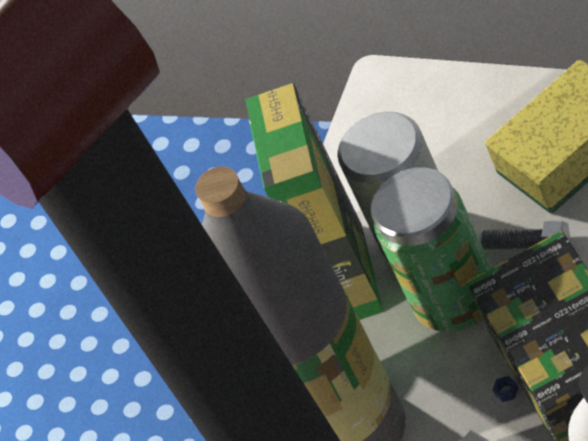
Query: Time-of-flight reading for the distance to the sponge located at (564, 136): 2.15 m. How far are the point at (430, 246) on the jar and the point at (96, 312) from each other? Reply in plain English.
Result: 0.33 m
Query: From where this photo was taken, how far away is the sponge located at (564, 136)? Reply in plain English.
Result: It's 2.15 m.
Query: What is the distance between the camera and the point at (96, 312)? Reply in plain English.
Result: That's 2.24 m.
